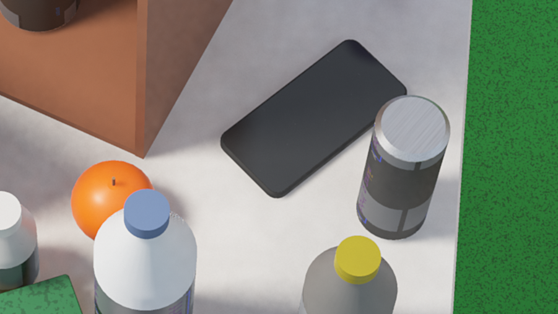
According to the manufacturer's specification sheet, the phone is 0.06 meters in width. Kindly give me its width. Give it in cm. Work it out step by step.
Actual size: about 6.0 cm (from the question)
No estimate is needed, so the answer is 6.0 cm.
